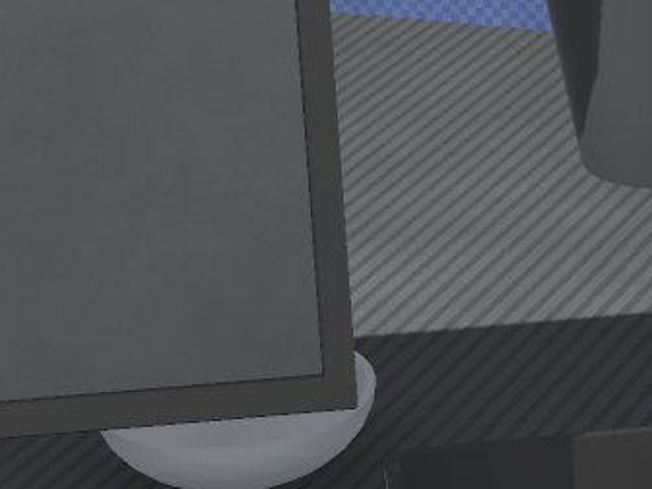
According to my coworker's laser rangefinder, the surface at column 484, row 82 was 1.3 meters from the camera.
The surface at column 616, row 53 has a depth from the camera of 1.145 meters.
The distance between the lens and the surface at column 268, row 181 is 0.775 meters.
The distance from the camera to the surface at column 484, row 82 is 1.3 meters.
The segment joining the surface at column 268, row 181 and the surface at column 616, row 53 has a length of 0.394 meters.
